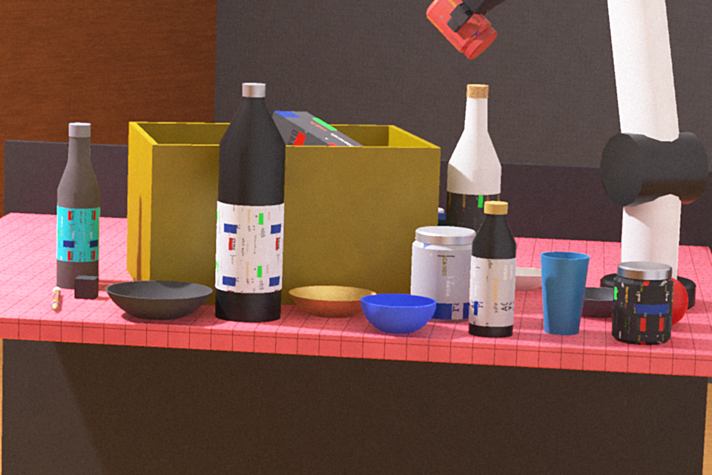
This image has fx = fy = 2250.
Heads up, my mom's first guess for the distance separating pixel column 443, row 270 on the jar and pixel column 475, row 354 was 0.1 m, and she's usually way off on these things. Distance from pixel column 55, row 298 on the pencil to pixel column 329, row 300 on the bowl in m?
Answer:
0.37 m or so.
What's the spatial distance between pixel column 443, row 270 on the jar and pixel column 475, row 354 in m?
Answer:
0.15 m
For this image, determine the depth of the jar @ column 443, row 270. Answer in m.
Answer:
I'd estimate 2.99 m.
